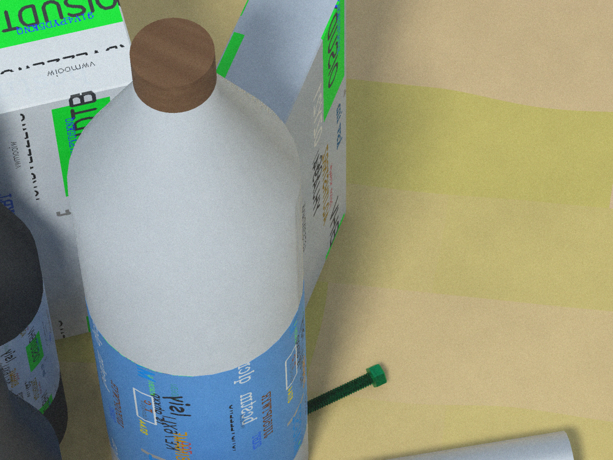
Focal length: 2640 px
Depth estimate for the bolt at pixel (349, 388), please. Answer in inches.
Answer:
47.2 inches
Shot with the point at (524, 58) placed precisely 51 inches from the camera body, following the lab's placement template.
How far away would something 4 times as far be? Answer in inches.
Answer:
204 inches
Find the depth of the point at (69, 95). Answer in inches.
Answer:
41.7 inches
